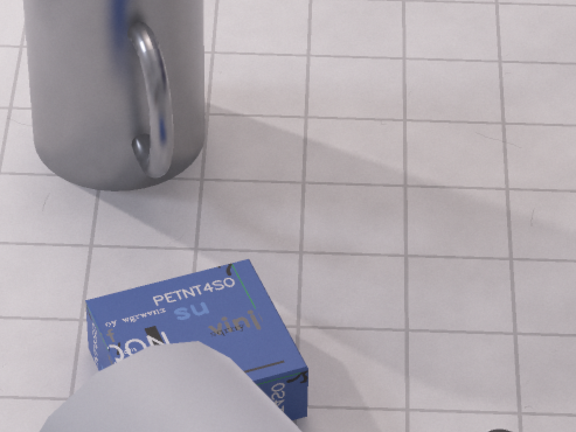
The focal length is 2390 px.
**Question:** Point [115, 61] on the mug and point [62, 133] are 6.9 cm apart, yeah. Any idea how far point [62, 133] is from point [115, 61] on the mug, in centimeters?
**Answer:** 6.9 cm

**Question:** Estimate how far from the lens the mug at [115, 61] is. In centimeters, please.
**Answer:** Around 131.1 cm

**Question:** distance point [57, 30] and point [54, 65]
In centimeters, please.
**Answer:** Around 2.7 cm

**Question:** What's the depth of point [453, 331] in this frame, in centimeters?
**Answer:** Around 129.6 cm

